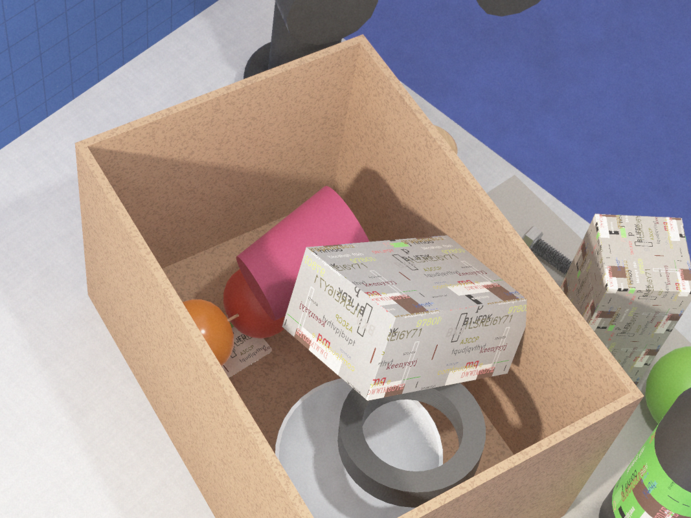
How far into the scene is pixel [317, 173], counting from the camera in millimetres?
1215 millimeters.
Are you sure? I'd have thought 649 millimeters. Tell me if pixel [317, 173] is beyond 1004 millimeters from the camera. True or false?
True.
